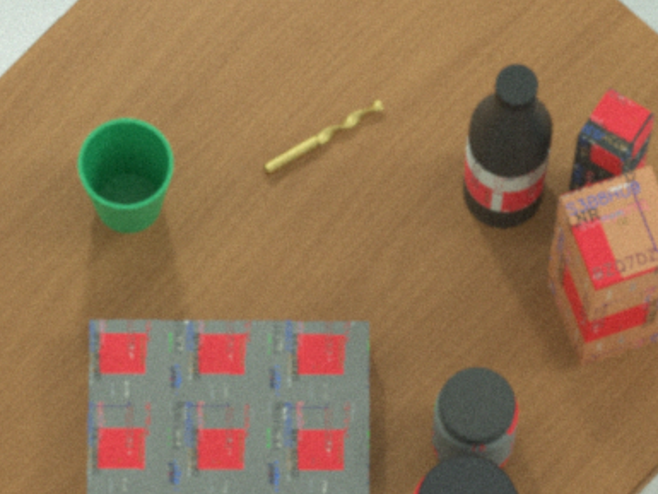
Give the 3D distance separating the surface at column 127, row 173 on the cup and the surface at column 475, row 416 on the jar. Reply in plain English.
Roughly 0.34 m.
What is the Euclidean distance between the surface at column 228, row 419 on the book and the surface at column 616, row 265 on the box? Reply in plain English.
~0.32 m
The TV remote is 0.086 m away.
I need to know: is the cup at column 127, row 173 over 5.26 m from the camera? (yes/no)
No.
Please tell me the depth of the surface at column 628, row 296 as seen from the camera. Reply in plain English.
Maybe 3.83 m.
